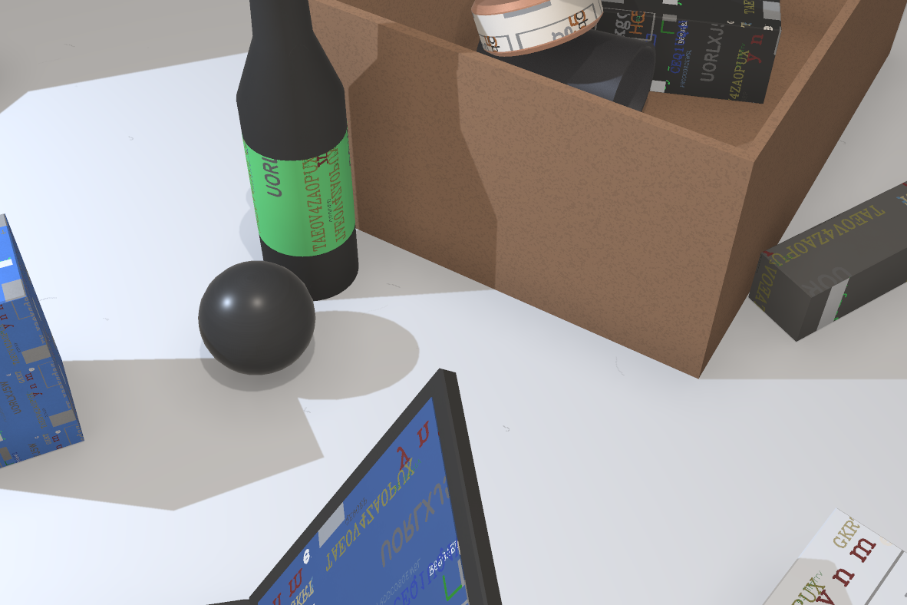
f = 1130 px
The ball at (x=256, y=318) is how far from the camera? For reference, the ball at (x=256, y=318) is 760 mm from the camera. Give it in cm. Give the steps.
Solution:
Distance from the camera ≈ 76.0 cm, as given
So the depth is 76.0 cm.
